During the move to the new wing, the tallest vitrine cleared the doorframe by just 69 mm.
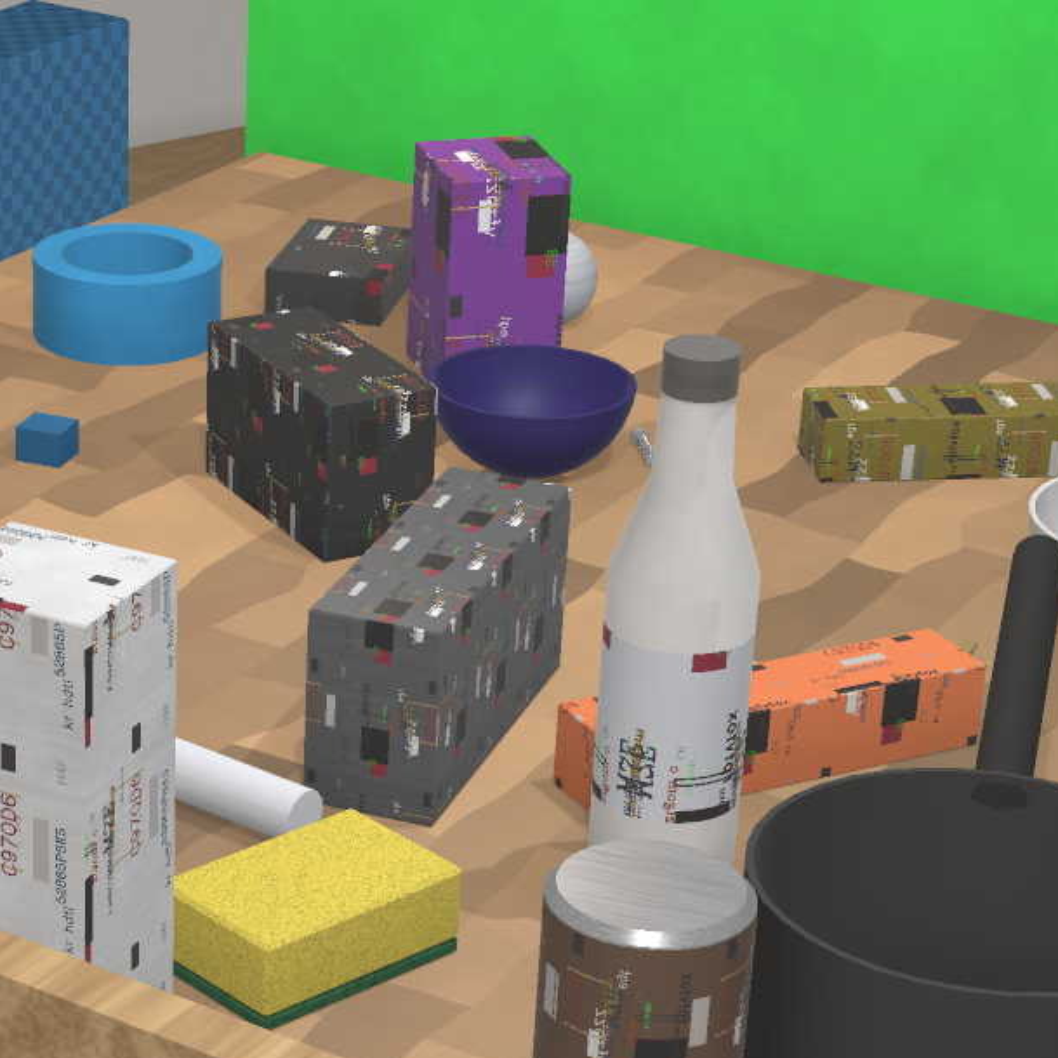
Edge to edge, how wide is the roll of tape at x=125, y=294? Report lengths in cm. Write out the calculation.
Distance: about 198.8 cm
Opposite edges: (33, 294), (219, 294)
Span in the image = 219 - 33 = 186 px
Focal length: about 3510 px
Real span = distance * span in the image / focal length = 198.8 * 186 / 3510 = 10.5 cm
